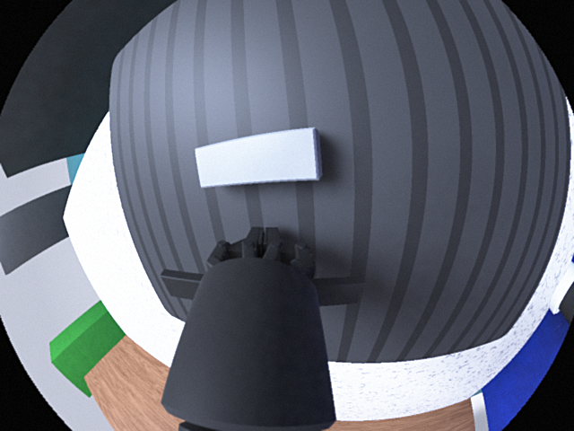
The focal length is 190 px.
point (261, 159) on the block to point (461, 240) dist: 15 cm
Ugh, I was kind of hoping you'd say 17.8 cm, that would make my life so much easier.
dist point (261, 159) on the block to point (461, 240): 15 cm
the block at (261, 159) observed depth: 9.9 cm
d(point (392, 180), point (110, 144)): 32.3 cm
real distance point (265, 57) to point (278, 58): 0.9 cm
